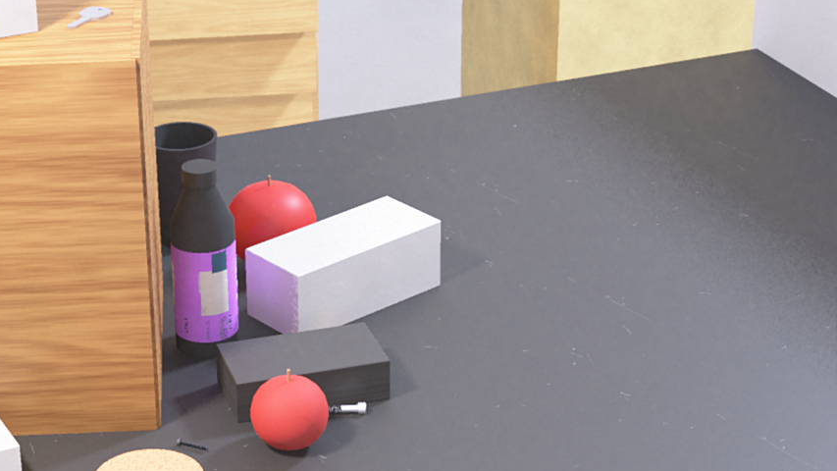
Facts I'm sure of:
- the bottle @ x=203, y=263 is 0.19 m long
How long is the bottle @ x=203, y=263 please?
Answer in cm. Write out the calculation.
Actual size ≈ 19.0 cm (from the question)
So the length is 19.0 cm.
